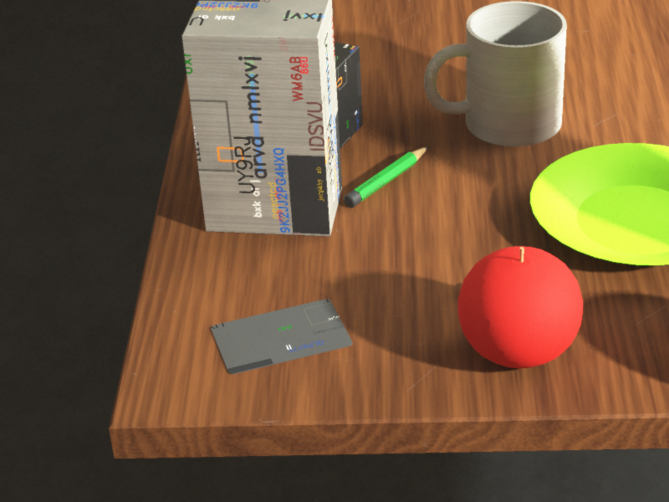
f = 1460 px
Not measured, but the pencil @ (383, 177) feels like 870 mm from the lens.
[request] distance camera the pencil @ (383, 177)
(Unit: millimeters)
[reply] 1124 mm
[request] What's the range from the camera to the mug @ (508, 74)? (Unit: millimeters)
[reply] 1131 mm
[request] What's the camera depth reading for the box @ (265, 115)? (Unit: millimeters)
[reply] 1024 mm
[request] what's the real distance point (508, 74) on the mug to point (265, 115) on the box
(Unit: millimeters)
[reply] 217 mm
